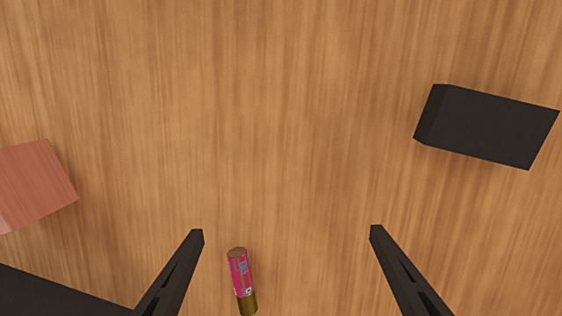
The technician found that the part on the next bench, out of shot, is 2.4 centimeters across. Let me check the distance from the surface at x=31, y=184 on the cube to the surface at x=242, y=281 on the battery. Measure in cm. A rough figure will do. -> about 15 centimeters
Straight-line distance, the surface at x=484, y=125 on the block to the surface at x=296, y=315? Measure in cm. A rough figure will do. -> about 18 centimeters
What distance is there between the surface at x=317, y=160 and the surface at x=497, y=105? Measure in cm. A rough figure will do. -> about 10 centimeters
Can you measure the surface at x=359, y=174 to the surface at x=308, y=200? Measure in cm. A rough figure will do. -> about 4 centimeters
